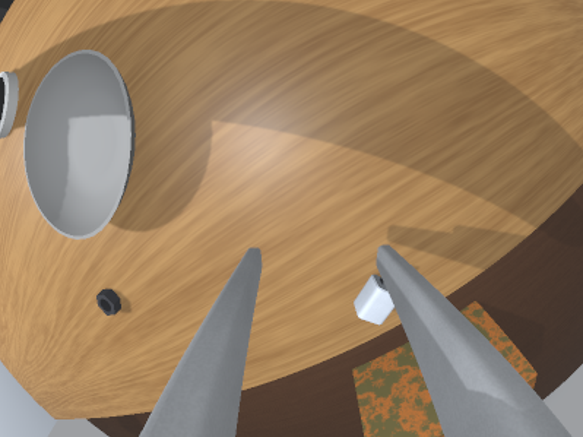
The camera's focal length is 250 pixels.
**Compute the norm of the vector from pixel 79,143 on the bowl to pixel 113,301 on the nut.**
Approx. 15.9 cm

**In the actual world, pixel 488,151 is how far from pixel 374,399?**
Approx. 129.8 cm

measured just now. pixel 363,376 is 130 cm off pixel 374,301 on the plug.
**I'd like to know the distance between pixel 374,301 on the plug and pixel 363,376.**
130 cm

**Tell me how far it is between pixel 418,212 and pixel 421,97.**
Approx. 8.7 cm

